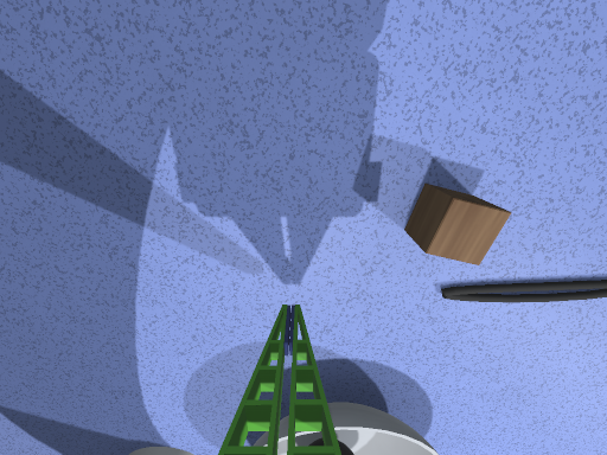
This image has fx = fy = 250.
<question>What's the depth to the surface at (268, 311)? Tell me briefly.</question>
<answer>Looks like 6.8 inches.</answer>
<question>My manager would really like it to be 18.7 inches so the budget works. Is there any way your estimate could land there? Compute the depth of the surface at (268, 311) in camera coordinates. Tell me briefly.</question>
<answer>Maybe 6.8 inches.</answer>
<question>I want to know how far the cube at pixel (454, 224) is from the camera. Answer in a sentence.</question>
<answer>The camera is 4.5 inches from the cube at pixel (454, 224).</answer>
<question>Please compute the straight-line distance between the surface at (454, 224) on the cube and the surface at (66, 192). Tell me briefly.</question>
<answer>Roughly 8.1 inches.</answer>
